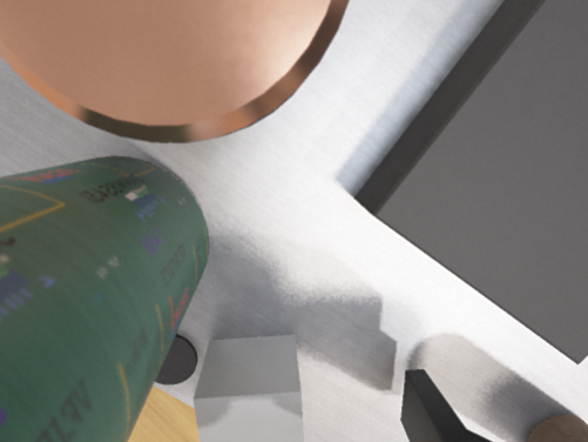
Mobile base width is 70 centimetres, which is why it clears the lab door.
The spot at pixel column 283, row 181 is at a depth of 12.5 centimetres.
